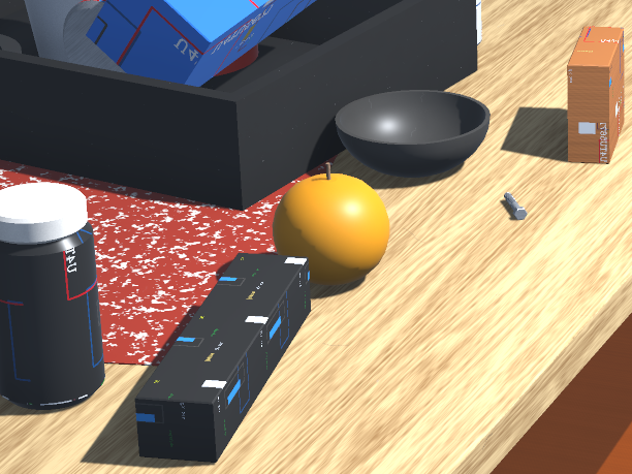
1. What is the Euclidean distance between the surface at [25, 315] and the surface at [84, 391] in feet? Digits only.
0.2
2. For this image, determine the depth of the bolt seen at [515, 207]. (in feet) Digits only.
6
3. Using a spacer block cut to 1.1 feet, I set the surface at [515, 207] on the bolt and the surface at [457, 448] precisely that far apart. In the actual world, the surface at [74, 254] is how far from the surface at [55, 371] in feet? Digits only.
0.2
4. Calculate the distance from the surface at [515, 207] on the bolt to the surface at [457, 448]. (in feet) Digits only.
1.1
